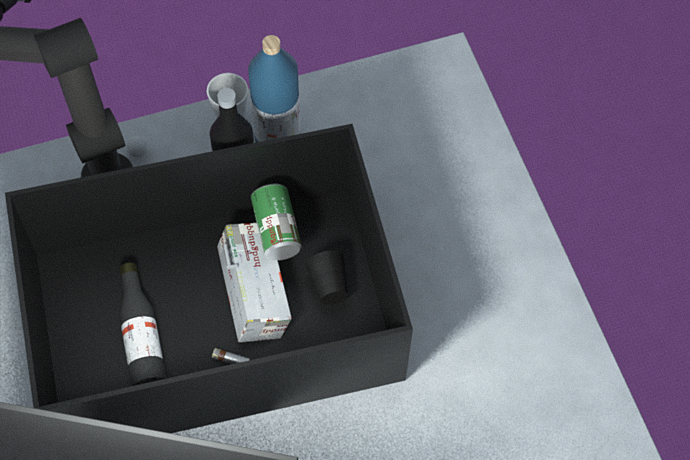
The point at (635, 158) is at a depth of 3.42 metres.
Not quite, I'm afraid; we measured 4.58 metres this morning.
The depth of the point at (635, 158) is 4.58 metres.
